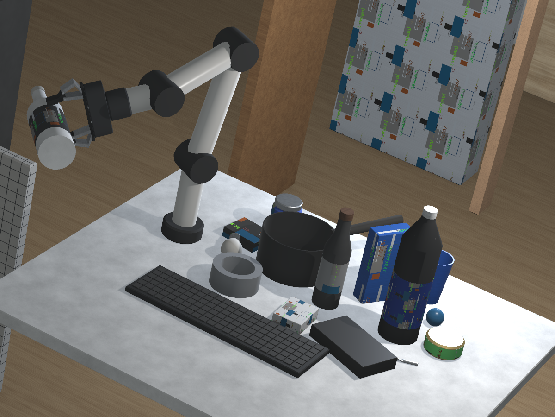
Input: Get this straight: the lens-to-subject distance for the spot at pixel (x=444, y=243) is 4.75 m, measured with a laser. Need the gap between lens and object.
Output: 4.75 m
